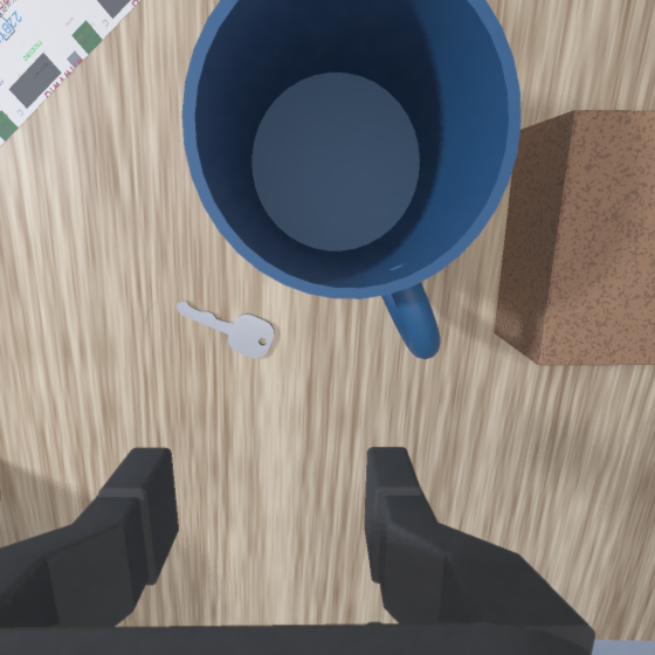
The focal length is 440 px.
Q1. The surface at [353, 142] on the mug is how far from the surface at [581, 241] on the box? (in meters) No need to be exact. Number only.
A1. 0.1

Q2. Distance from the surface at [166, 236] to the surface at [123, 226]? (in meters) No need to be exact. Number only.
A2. 0.02

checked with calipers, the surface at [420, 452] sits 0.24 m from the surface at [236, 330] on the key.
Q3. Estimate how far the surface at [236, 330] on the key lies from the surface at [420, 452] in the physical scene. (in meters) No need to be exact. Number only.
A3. 0.24

